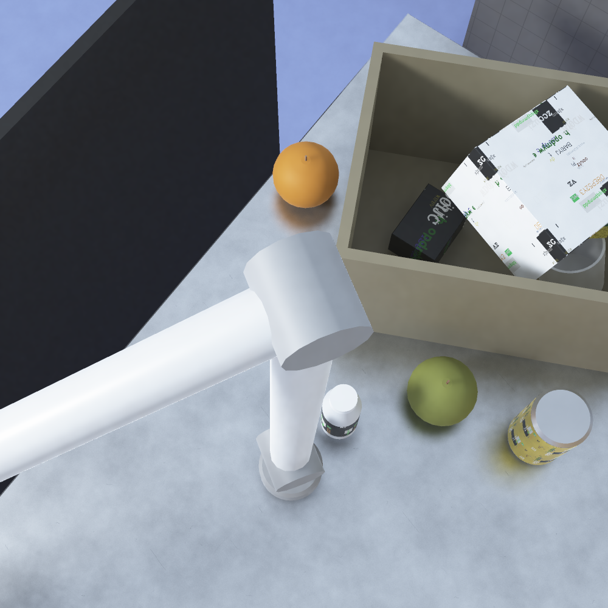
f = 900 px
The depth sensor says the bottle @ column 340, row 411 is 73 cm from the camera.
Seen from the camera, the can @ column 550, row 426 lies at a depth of 72.3 cm.
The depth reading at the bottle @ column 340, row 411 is 73 cm.
